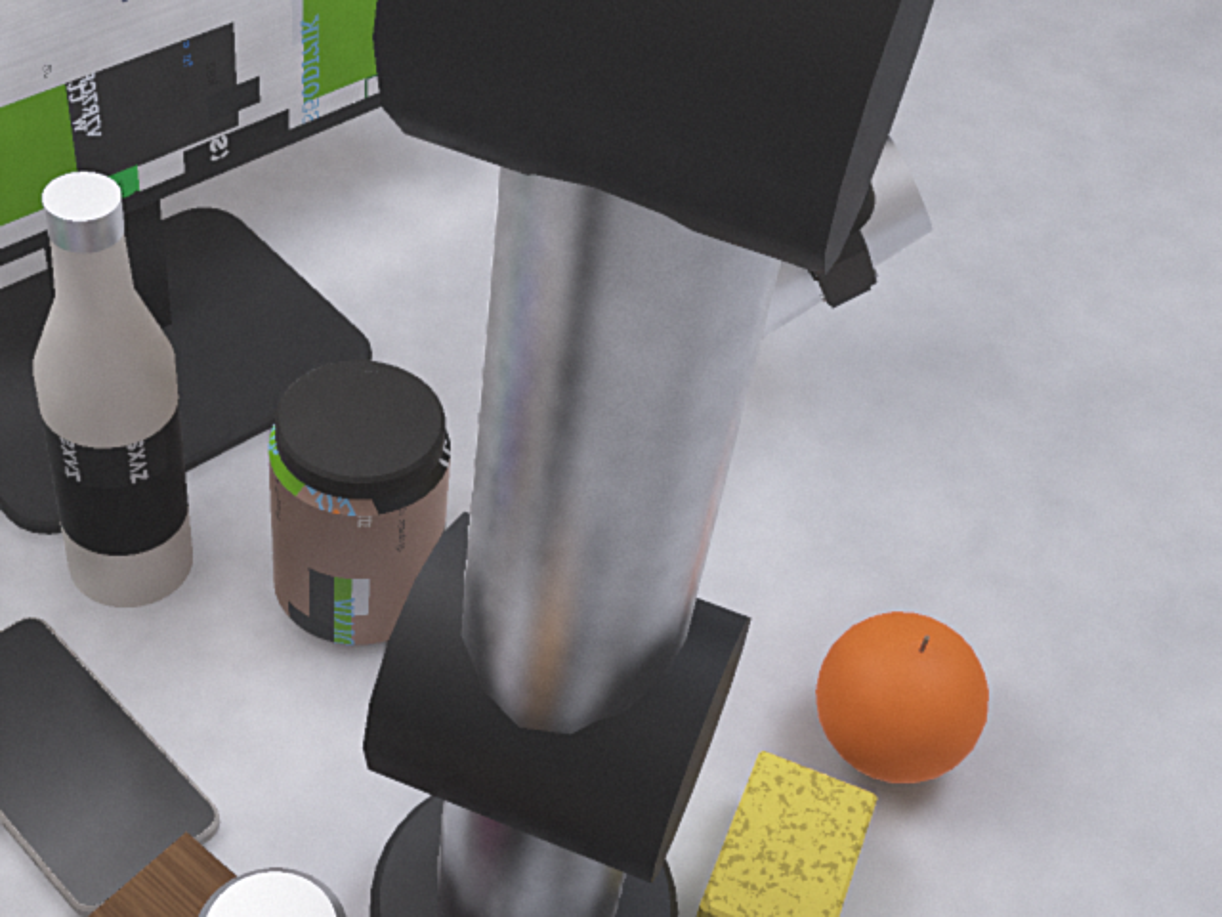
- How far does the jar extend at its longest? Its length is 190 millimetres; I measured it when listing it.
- 190 millimetres
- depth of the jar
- about 1039 millimetres
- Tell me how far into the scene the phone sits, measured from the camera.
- about 1052 millimetres
